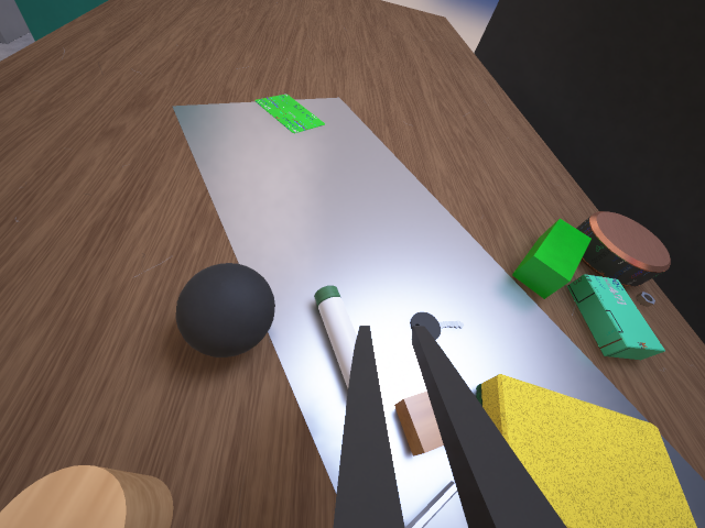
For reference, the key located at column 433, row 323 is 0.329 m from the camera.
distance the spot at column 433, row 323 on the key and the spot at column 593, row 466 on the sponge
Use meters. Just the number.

0.159

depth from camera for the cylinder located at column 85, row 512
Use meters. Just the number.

0.13

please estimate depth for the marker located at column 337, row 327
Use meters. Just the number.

0.279

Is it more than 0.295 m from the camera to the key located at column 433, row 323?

Yes

